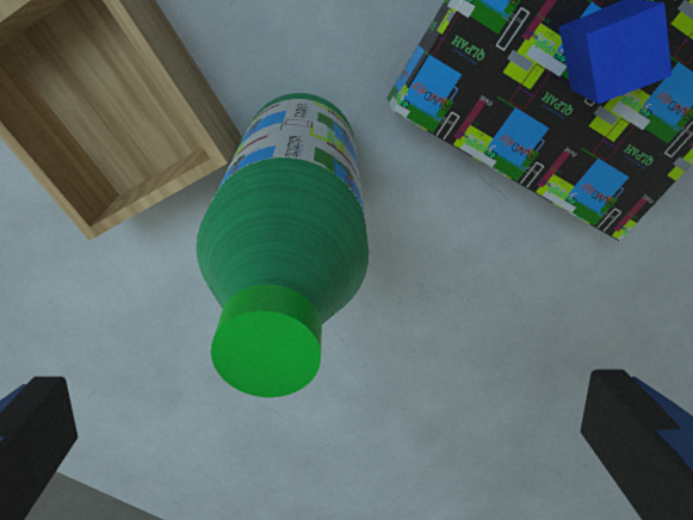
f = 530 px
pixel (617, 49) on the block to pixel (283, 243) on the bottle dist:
16.5 centimeters.
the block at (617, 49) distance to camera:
22.3 centimeters.
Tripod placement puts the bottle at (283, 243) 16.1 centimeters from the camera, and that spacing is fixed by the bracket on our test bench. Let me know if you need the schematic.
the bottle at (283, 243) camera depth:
16.1 centimeters.
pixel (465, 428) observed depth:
41.6 centimeters.
